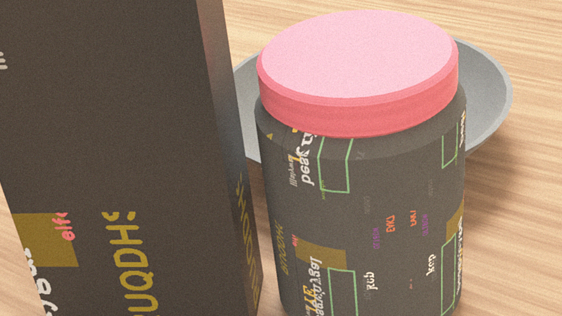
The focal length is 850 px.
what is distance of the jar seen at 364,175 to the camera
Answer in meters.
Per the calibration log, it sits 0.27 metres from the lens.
0.27 metres
